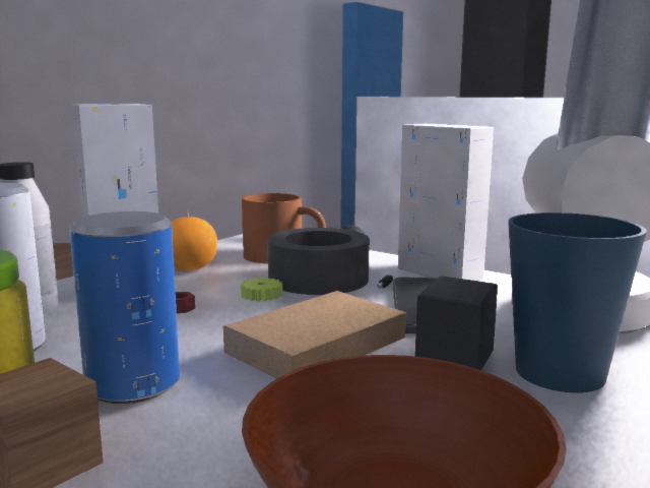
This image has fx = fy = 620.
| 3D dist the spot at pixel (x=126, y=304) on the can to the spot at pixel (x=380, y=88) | 91.1 inches |
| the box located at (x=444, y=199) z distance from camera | 26.9 inches |
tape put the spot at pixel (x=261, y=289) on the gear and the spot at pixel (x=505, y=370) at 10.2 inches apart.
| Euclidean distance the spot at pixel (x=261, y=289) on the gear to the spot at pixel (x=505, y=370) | 10.2 inches |
